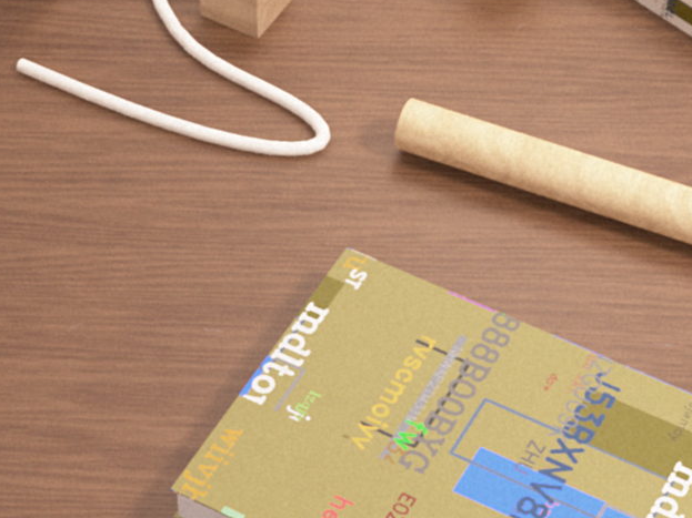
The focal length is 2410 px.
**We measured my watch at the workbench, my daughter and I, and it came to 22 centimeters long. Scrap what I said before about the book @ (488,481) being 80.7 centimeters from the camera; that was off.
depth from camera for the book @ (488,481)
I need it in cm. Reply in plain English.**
The depth of the book @ (488,481) is 99.2 centimeters.

